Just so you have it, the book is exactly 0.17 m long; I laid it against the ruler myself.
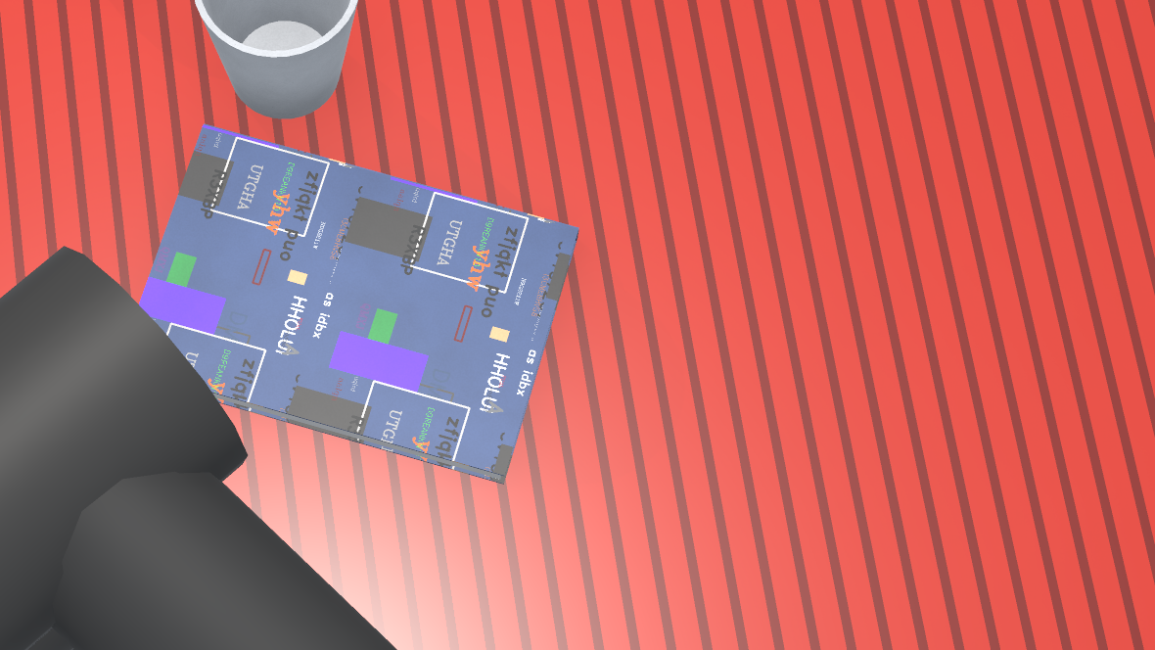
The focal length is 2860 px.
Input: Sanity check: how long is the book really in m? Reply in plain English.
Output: The span of the book along its longest direction is 0.17 m.
